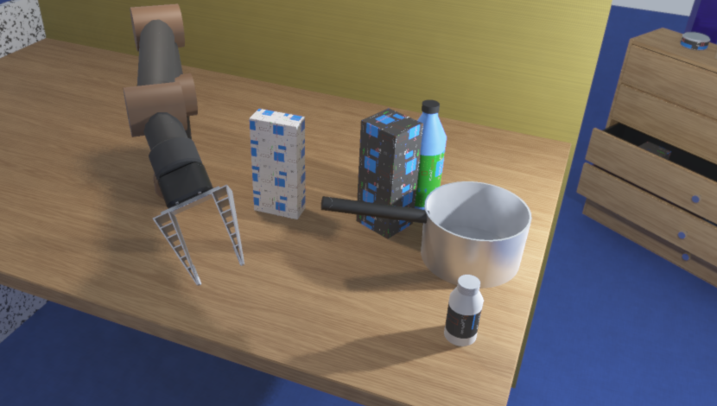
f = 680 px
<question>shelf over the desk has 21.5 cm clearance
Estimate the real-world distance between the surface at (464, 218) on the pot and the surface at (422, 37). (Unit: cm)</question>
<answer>49.2 cm</answer>
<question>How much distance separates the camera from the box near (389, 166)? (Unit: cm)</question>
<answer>109.7 cm</answer>
